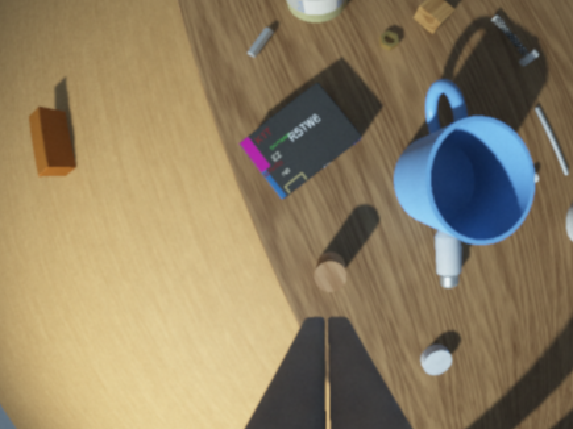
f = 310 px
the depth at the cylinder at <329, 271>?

The cylinder at <329, 271> sits 0.239 metres from the camera.

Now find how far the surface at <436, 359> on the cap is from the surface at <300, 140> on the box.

The straight-line distance between the surface at <300, 140> on the box and the surface at <436, 359> on the cap is 0.246 metres.

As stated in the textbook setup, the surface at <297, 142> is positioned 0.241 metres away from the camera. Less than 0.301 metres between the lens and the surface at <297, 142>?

Yes.

